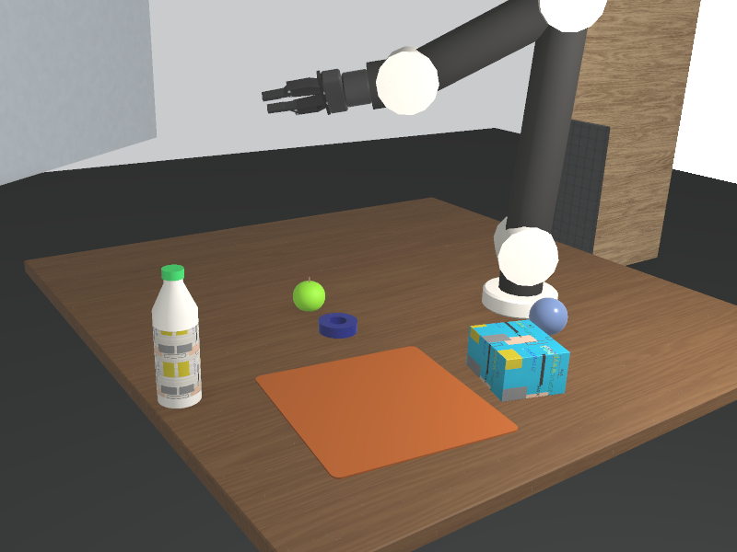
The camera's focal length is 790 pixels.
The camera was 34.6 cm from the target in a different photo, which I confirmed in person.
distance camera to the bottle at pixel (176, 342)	108.5 cm
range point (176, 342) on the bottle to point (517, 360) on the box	48.4 cm
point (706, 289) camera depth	349.5 cm
